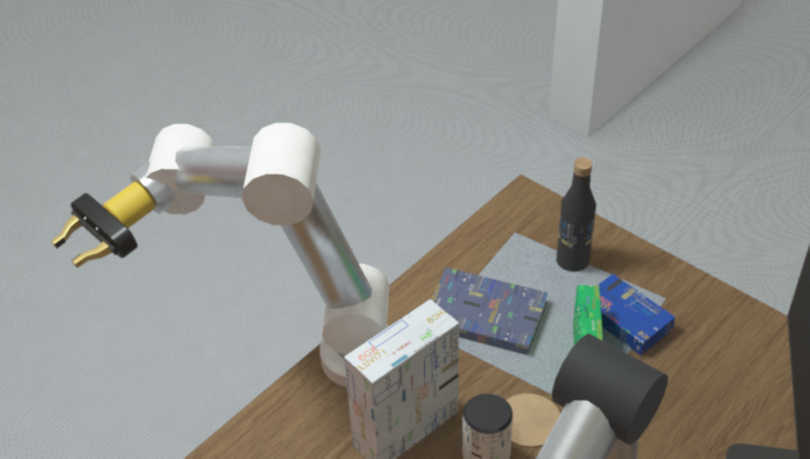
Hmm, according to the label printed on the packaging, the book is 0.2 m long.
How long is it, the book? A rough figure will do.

The true length of the book, not its pixel size, is 0.2 m.

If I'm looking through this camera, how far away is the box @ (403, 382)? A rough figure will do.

The distance between the lens and the box @ (403, 382) is 1.8 m.

